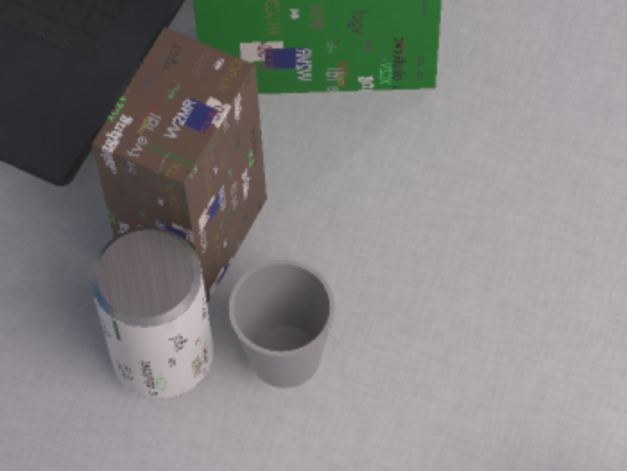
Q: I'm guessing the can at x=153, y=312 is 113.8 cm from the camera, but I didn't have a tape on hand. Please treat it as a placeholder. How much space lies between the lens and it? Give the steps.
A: Physical size ≈ 6.3 cm
Edge pixels: (102, 327), (204, 299)
Size in pixels = √((204 - 102)² + (327 - 299)²) = 106 px
Focal length ≈ 2040 px
Depth = focal length · physical size / size in pixels = 2040 · 6.3 / 106 = 121.2 cm
